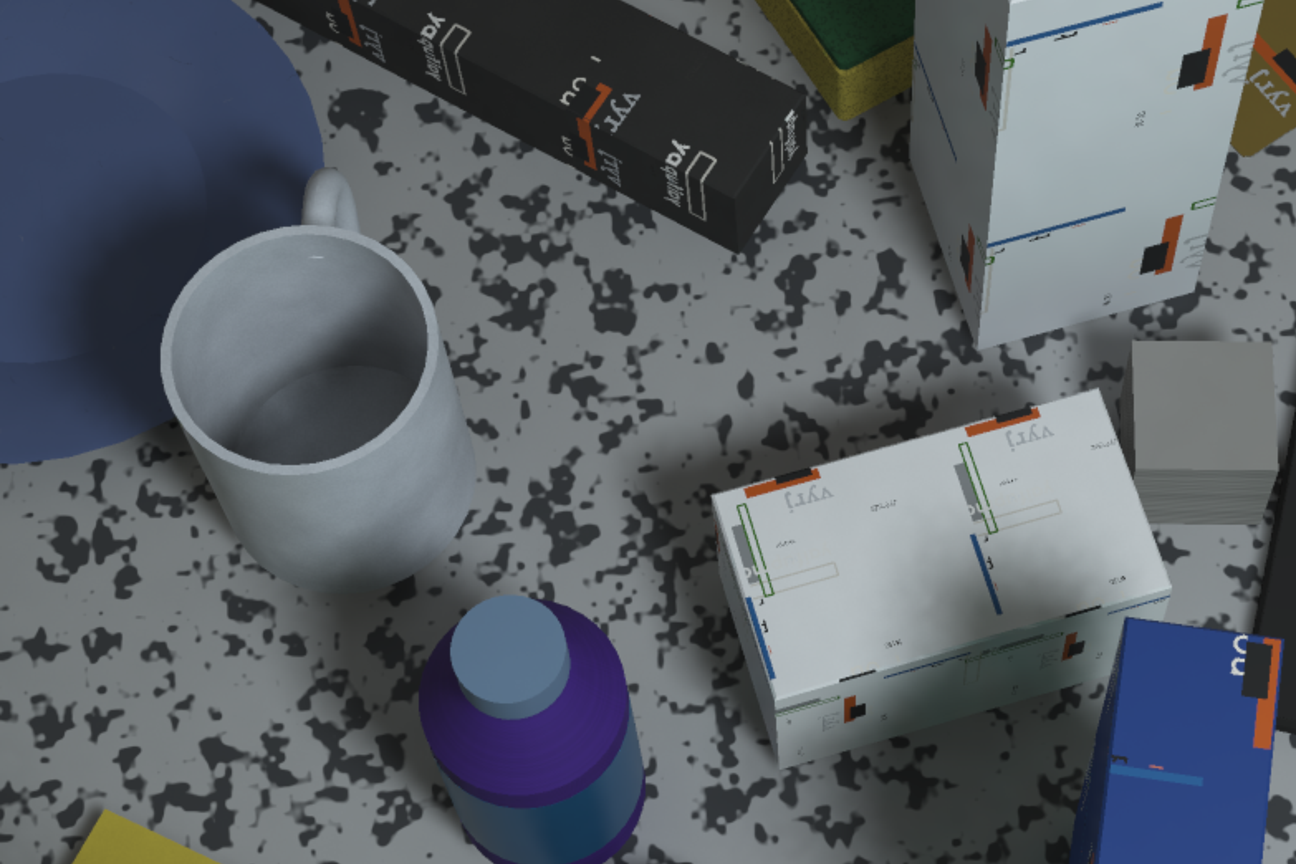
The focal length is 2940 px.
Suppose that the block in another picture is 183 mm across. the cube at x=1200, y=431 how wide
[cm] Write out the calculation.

Depth ≈ 88.0 cm
Endpoints: (1121, 432), (1275, 432)
Size in the image = 1275 - 1121 = 154 px
Physical size = depth × size in the image / focal length = 88.0 × 154 / 2940 = 4.6 cm
